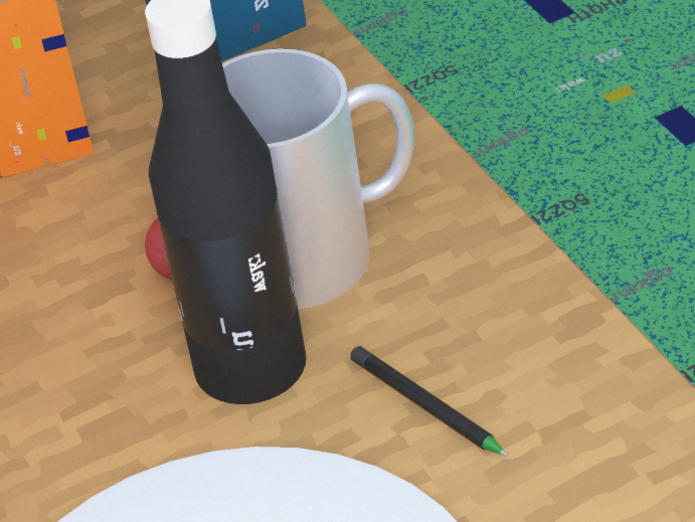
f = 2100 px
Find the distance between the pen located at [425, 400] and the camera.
Roughly 106.2 centimeters.

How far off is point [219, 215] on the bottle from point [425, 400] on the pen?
Approximately 15.1 centimeters.

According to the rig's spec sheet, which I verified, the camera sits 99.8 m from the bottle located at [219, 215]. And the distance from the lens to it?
It looks closer to 99.8 centimeters, so I'd double-check that 99.8 m.

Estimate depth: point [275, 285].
104.4 centimeters, roughly.

